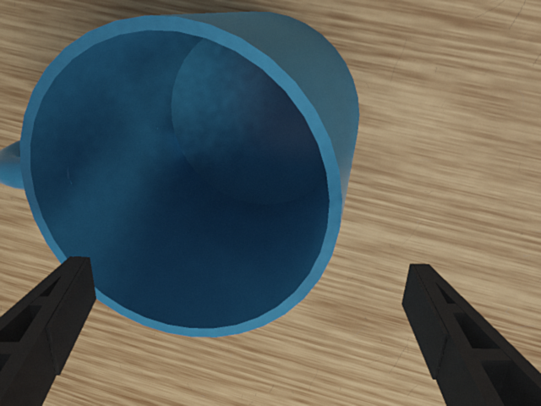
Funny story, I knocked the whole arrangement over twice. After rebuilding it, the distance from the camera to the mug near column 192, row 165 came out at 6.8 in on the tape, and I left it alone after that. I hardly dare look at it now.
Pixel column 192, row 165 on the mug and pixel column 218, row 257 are 1.9 in apart.
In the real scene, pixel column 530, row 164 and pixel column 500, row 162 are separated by 0.3 in, point to point.
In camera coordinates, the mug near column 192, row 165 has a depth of 6.8 in.
